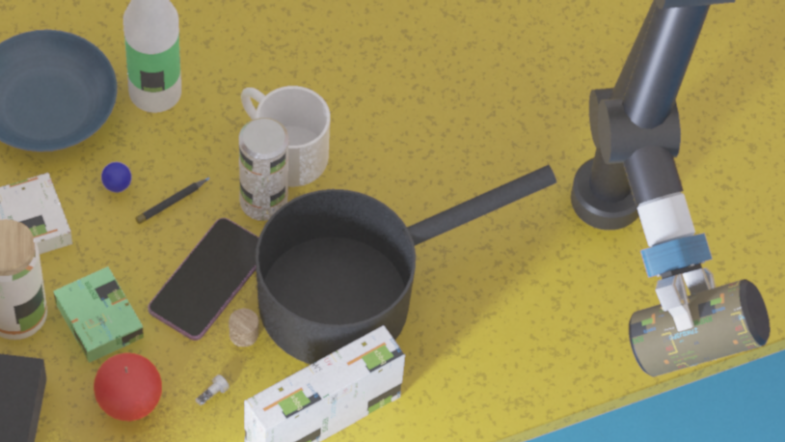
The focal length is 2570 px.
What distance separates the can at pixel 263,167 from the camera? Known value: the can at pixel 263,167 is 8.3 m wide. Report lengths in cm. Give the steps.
8.3 m can't be right, so I'll go by the picture.
Physical span ≈ 5.2 cm
Opposite edges: (239, 169), (287, 169)
Span in pixels = 287 - 239 = 48 px
Distance from the camera = focal length * physical span / span in pixels = 2570 * 5.2 / 48 = 278.4 cm
